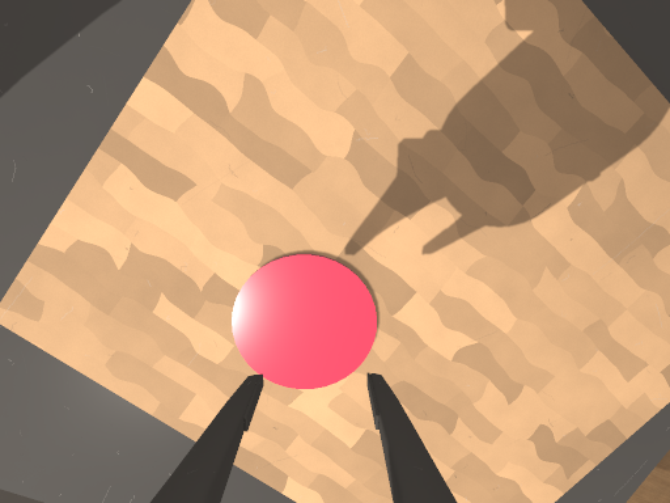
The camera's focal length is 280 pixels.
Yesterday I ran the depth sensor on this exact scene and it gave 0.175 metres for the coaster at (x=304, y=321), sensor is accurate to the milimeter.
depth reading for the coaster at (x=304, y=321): 0.175 metres
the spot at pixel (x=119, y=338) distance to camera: 0.178 metres
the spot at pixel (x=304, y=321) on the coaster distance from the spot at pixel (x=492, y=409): 0.149 metres
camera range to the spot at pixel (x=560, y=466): 0.209 metres
